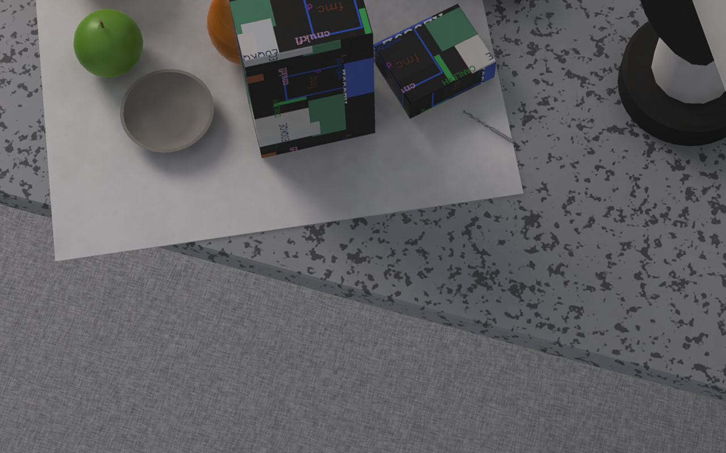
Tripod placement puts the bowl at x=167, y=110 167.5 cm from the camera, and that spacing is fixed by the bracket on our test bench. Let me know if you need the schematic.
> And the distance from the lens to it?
167.5 cm
